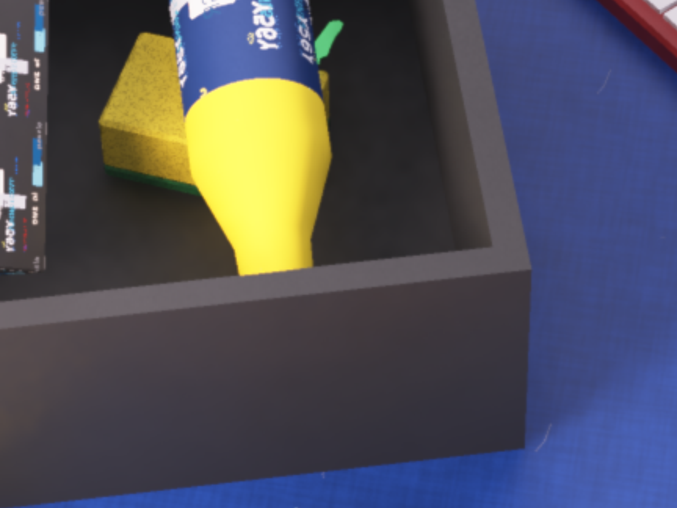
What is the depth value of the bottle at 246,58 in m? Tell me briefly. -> Maybe 1.39 m.
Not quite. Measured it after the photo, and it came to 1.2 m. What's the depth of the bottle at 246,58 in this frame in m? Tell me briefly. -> Depth: 1.2 m.
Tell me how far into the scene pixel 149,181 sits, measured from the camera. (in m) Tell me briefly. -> The depth is 1.27 m.
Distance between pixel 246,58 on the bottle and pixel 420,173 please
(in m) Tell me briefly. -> Straight line: 0.11 m.
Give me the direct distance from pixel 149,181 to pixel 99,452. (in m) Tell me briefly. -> Straight line: 0.15 m.
